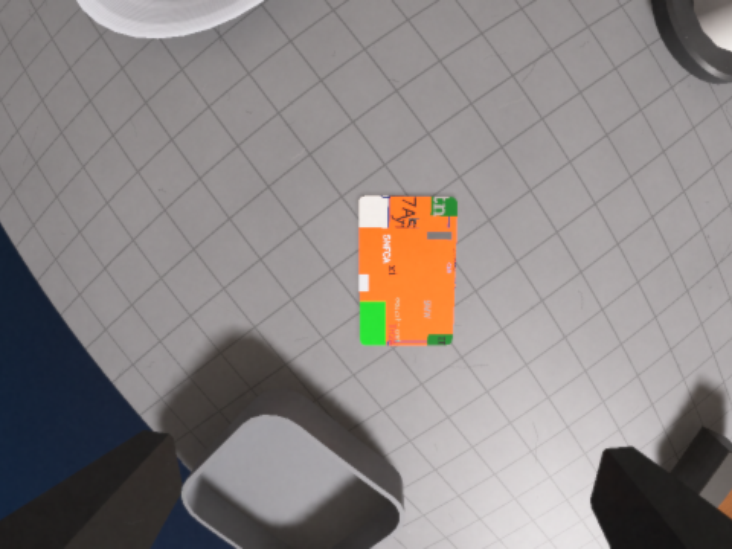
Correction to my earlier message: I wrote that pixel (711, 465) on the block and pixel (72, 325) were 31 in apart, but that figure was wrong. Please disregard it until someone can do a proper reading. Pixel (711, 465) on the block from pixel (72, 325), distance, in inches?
17.9 in.
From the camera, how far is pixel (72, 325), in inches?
11.3 in.
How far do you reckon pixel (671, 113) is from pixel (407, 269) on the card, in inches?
7.5 in.
